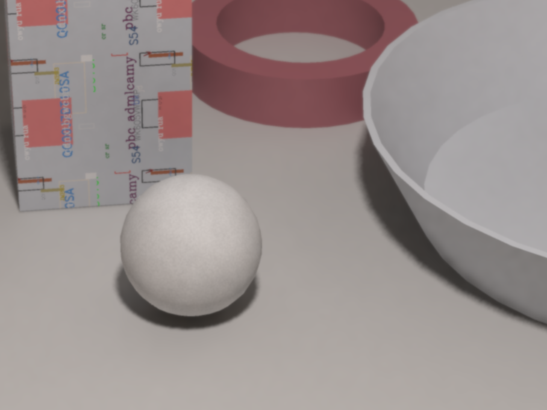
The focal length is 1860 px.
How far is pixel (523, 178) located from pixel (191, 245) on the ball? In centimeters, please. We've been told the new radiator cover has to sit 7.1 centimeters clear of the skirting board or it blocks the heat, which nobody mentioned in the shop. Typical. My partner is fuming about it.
17.6
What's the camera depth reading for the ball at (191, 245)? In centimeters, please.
65.2
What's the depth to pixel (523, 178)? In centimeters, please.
76.5
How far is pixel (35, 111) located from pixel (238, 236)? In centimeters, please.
11
